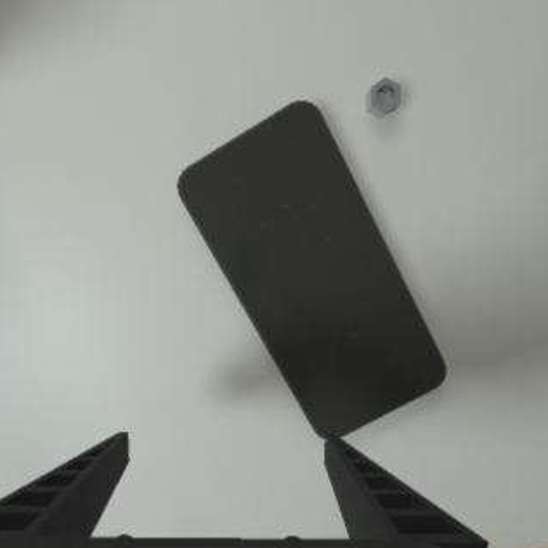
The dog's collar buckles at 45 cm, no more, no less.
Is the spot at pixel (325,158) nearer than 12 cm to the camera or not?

no

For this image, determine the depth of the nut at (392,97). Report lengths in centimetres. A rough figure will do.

18 cm

